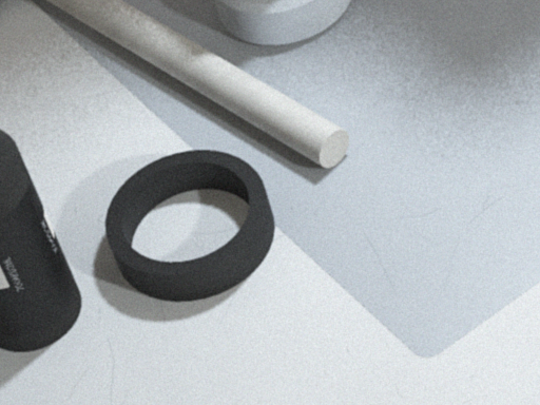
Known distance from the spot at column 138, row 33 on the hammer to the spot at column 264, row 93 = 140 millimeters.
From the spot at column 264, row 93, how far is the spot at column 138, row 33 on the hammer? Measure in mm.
140

